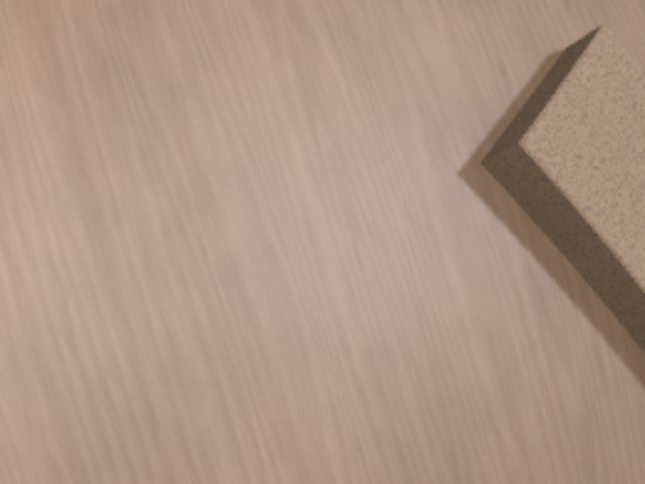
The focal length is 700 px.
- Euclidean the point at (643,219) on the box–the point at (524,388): 7 cm
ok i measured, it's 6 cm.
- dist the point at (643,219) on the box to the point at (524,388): 6 cm
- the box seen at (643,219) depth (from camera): 19 cm
